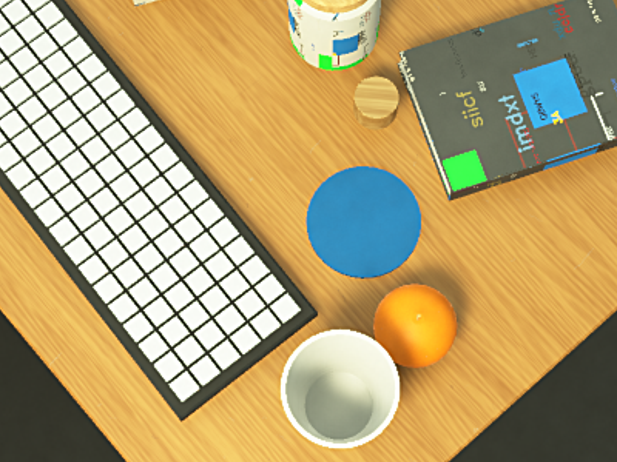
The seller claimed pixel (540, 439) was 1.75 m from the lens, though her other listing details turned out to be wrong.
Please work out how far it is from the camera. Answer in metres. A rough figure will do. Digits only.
1.61
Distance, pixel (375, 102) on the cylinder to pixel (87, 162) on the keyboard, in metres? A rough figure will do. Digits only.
0.23
